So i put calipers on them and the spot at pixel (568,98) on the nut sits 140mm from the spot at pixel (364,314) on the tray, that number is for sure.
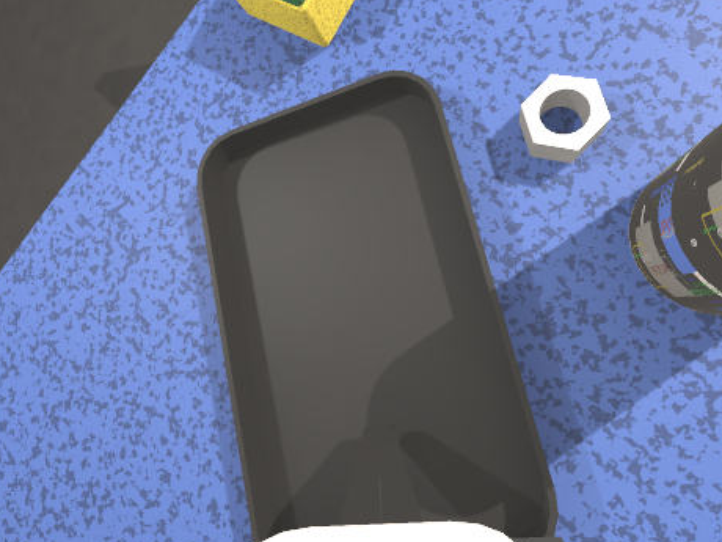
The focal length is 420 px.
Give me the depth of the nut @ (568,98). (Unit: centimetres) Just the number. 18.5
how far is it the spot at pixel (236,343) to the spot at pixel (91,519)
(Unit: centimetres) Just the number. 13.9
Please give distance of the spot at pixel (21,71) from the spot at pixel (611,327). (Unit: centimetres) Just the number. 163.1
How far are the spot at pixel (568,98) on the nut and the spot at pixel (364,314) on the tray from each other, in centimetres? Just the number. 14
